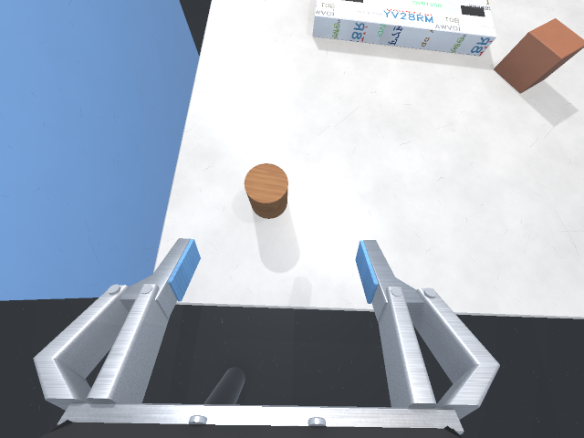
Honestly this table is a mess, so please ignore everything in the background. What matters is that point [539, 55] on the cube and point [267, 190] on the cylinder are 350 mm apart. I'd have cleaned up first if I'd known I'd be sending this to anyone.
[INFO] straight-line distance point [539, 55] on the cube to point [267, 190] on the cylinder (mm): 350
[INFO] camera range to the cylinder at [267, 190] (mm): 193
